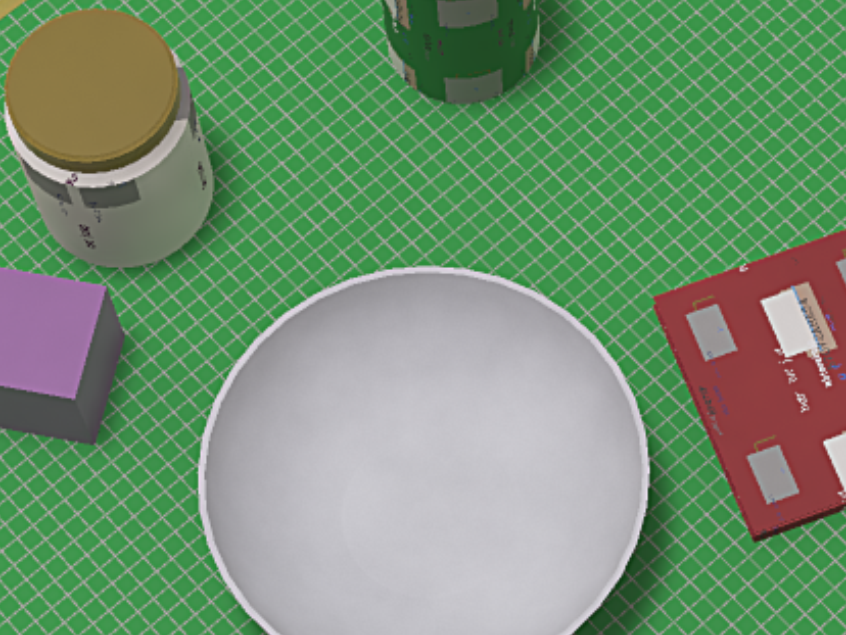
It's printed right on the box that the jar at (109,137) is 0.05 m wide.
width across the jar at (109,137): 0.05 m.
